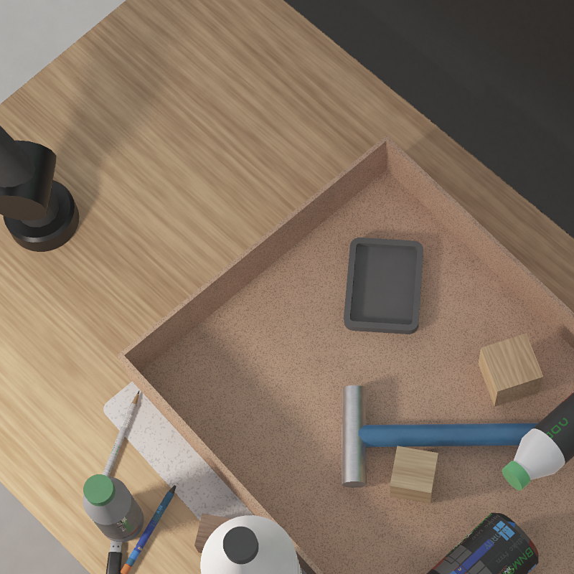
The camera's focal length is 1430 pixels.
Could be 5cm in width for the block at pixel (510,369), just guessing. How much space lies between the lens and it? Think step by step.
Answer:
True size ≈ 6.2 cm
Edges: (484, 378), (537, 360)
Apparent size = √((537 − 484)² + (378 − 360)²) = 56 px
Depth = focal length × true size / apparent size = 1430 × 6.2 / 56 = 158.3 cm
